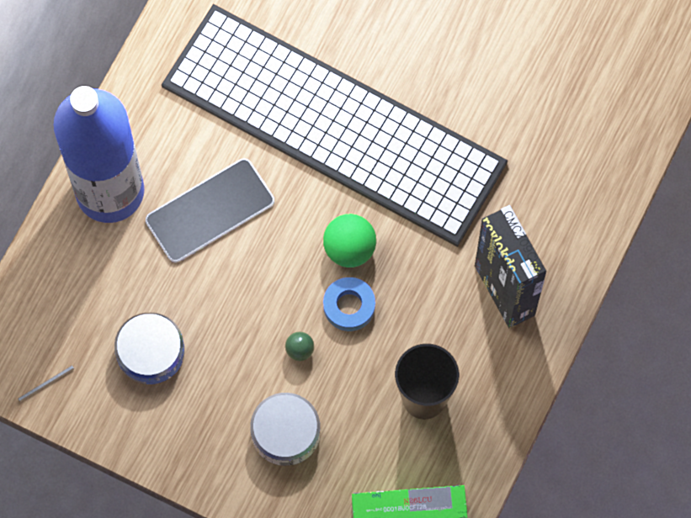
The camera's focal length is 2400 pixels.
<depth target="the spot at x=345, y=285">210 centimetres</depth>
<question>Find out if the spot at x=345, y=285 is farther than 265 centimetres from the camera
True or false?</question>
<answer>false</answer>
